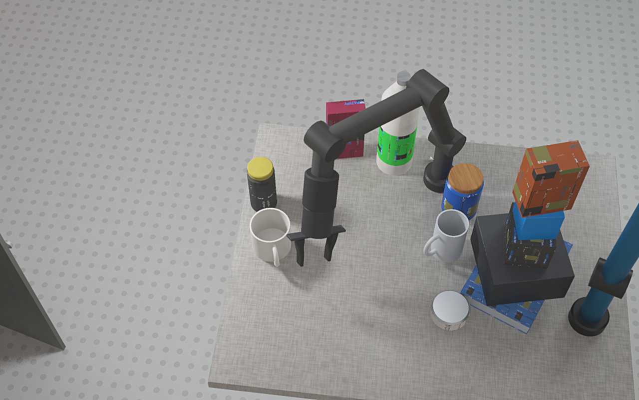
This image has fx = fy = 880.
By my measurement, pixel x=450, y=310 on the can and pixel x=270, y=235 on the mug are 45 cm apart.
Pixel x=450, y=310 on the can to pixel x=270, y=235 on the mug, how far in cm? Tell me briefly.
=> 45 cm
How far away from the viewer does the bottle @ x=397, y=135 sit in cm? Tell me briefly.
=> 202 cm.
